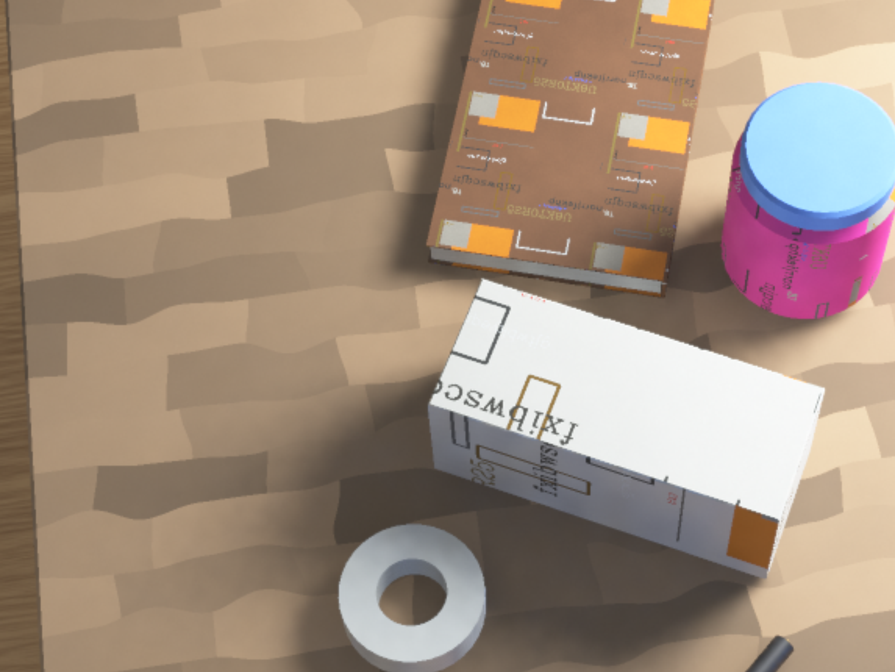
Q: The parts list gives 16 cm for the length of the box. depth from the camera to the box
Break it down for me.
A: True span = 16.0 cm (your figure)
Edge pixels: (444, 366), (797, 484)
Apparent span = √((797 − 444)² + (484 − 366)²) = 372 px
Focal length ≈ 2310 px
Depth = focal length × true span / apparent span = 2310 × 16.0 / 372 = 99.4 cm
